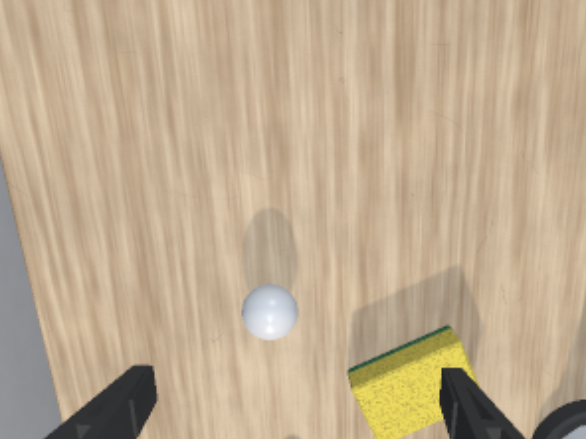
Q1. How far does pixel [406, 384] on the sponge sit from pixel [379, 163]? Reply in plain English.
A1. That's roughly 16.2cm.

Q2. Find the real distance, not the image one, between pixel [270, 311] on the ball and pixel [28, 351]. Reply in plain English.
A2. My estimate is 94.8cm.

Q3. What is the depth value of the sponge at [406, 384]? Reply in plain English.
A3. Close to 40.5cm.

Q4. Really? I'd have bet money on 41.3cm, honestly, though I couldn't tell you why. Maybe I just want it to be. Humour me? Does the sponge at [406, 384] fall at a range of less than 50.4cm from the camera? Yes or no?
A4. Yes.

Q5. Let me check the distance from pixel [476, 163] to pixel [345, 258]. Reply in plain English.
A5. Roughly 11.4cm.

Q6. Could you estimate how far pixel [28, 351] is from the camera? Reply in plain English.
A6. It's roughly 115.6cm from the lens.

